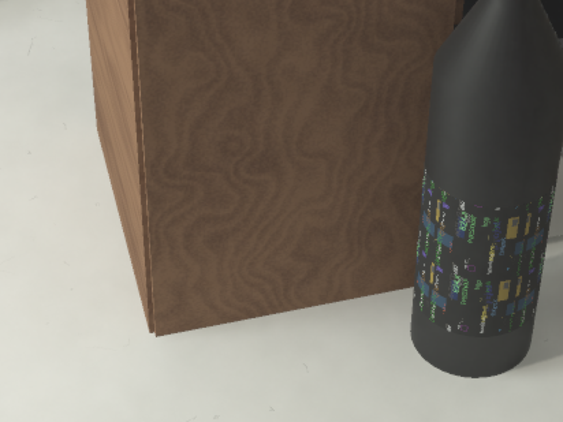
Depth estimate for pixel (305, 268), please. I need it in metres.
Pixel (305, 268) sits about 0.99 meters away.
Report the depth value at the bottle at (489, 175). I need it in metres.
0.85 meters or so.
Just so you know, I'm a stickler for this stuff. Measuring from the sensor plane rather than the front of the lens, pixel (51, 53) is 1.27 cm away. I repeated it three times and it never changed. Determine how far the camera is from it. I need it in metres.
It looks closer to 1.27 meters, so I'd double-check that 1.27 cm.
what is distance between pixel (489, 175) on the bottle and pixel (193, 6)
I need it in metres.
The distance is about 0.21 meters.
